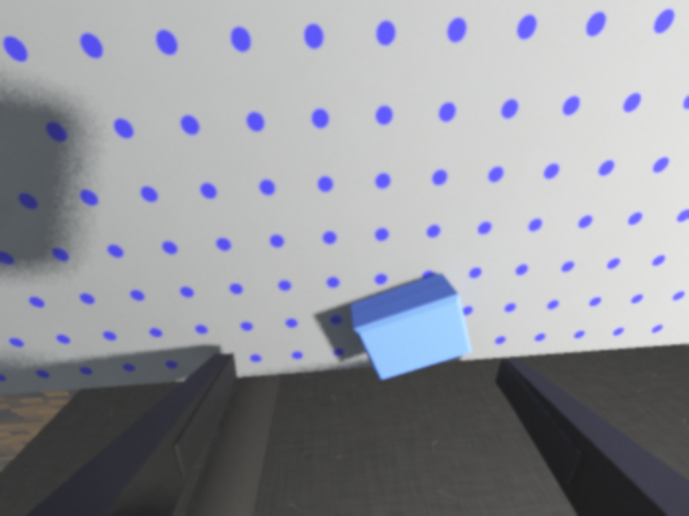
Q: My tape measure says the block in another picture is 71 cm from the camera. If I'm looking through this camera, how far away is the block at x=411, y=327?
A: Estimated at 8.7 cm.
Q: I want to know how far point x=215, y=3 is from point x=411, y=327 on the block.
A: Straight line: 10.3 cm.
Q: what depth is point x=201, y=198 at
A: 8.1 cm or so.
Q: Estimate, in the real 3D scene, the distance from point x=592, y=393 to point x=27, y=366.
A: Straight line: 55.4 cm.
